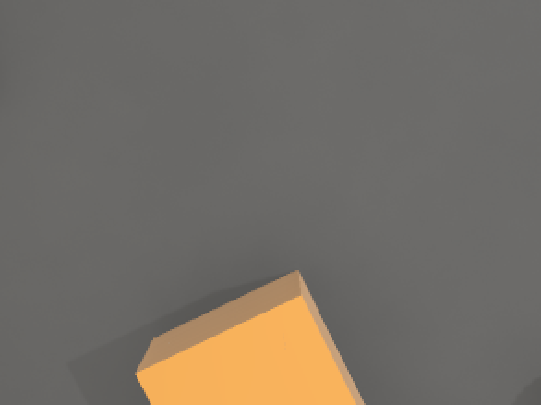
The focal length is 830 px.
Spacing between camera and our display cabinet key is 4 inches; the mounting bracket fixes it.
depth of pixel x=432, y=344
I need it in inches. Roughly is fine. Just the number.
12
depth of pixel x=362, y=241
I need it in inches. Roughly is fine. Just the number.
12
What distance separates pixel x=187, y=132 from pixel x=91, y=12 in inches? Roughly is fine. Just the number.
2
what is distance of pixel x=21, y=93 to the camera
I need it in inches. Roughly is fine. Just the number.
11
